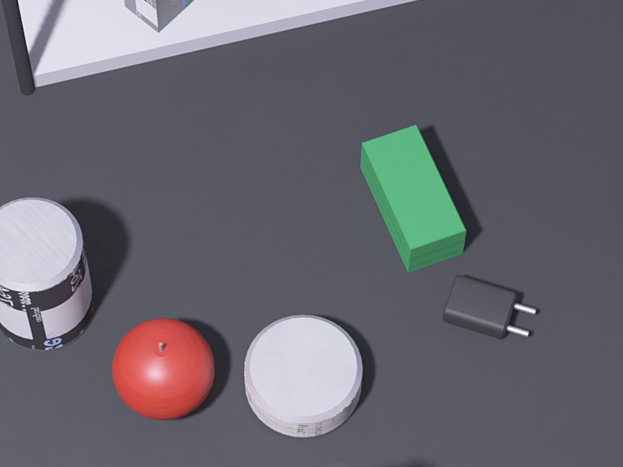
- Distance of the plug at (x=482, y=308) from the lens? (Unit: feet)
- 5.4 ft
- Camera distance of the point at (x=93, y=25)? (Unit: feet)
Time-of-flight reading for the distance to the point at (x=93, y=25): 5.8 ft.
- 5.8 ft
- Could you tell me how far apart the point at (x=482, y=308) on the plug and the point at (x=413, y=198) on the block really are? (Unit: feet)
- 0.3 ft
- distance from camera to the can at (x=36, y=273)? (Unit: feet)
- 5.1 ft
